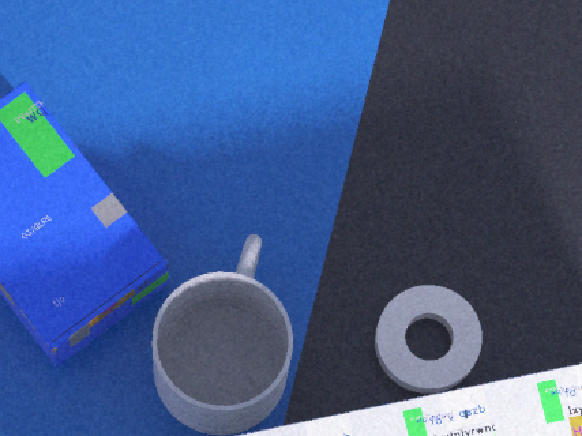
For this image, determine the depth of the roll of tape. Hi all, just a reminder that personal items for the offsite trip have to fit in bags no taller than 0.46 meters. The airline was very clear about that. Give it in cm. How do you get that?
Physical span: about 6.8 cm
Endpoints: (382, 316), (475, 362)
Span in pixels = sqrt((475 - 382)^2 + (362 - 316)^2) = 104 px
Focal length: about 2960 px
Depth = focal length * physical span / span in pixels = 2960 * 6.8 / 104 = 193.5 cm
